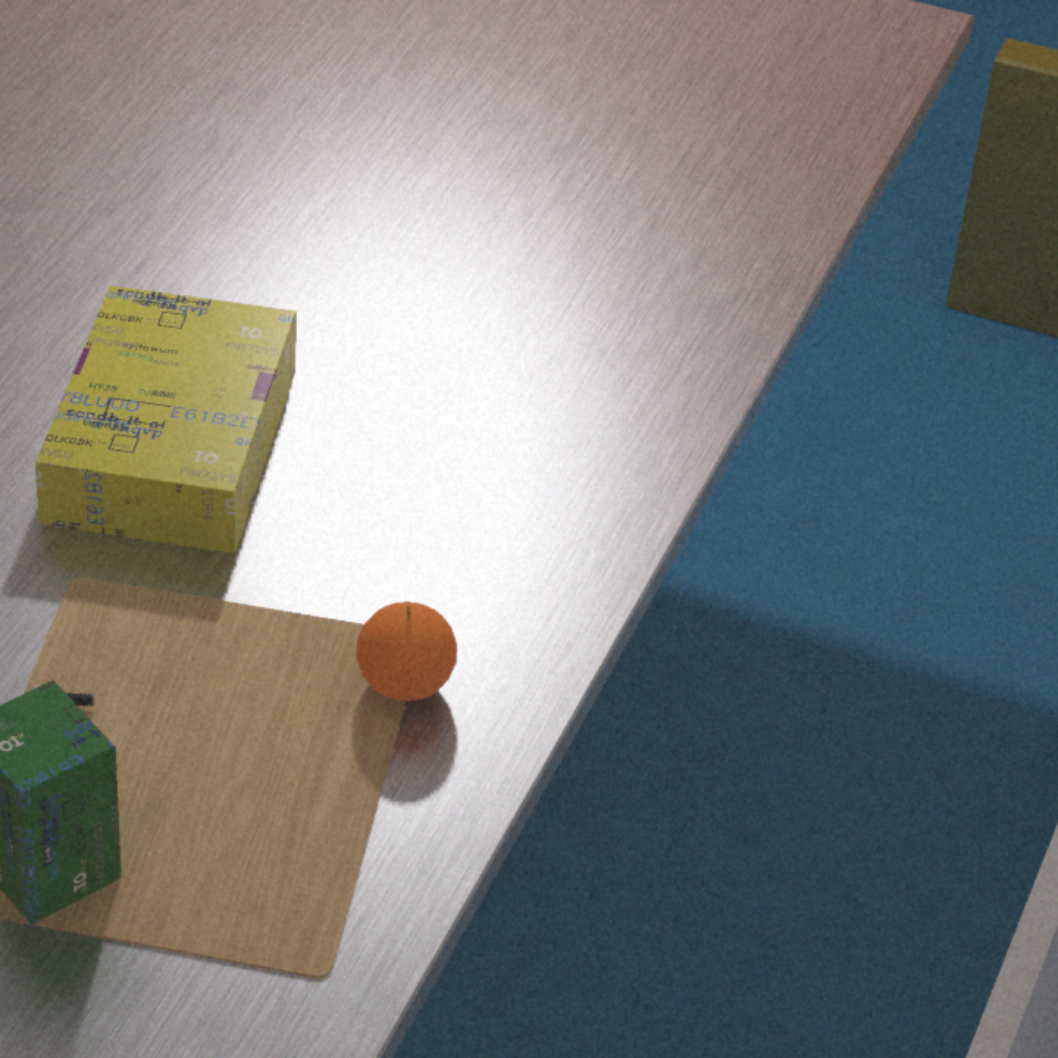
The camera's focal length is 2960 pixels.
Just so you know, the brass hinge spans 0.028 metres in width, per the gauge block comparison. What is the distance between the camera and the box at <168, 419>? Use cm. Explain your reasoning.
True span ≈ 16.0 cm
Endpoints: (61, 401), (273, 433)
Apparent span = sqrt((273 - 61)^2 + (433 - 401)^2) = 214 px
Depth = focal length * true span / apparent span = 2960 * 16.0 / 214 = 221.3 cm
